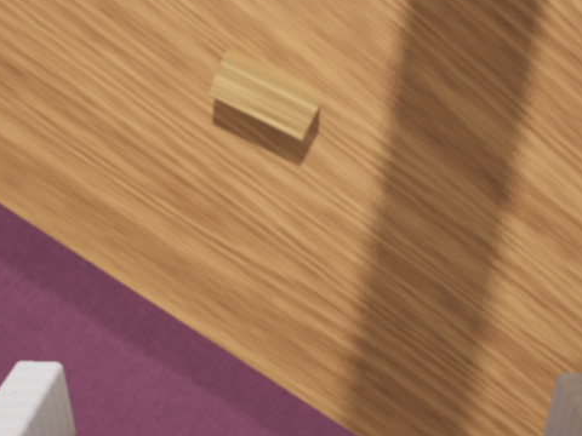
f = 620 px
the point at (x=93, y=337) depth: 1462 millimeters
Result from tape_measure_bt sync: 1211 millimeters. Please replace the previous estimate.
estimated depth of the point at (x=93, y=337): 1211 millimeters
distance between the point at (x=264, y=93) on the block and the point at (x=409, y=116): 70 millimeters
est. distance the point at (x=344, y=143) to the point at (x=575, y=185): 110 millimeters
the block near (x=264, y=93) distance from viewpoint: 259 millimeters
